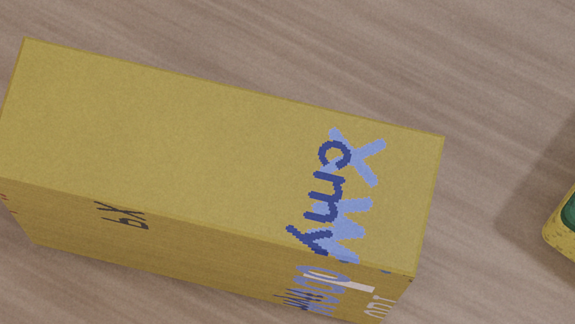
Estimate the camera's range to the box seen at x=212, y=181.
The camera sees the box seen at x=212, y=181 at a depth of 24.9 centimetres.

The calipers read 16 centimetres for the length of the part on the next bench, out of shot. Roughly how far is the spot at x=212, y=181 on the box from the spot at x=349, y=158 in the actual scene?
In the real scene, the spot at x=212, y=181 on the box and the spot at x=349, y=158 are separated by 2.8 centimetres, point to point.

